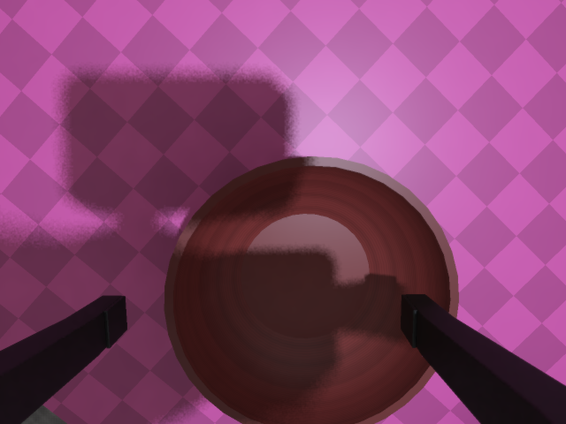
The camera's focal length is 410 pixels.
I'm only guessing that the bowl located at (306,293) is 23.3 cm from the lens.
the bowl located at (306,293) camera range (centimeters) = 17.2
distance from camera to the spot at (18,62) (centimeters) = 15.9
